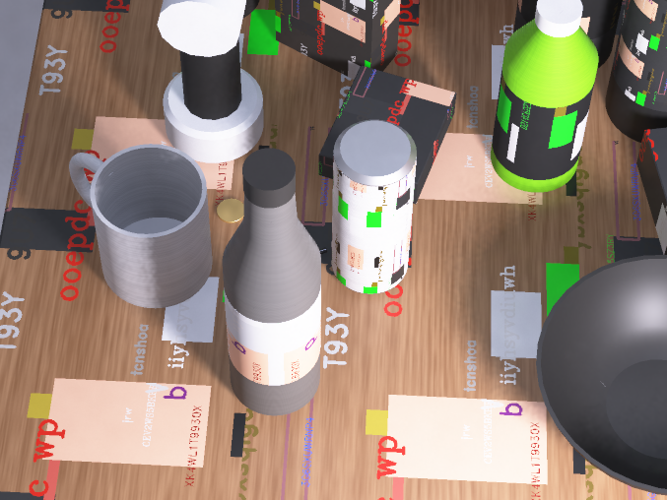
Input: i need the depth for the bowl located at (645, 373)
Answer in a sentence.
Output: The camera is separated from the bowl located at (645, 373) by 1214 millimetres.
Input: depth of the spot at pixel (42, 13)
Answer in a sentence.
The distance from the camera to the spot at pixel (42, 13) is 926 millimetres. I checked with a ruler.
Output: Relative to the camera, the spot at pixel (42, 13) sits at a depth of 926 millimetres.
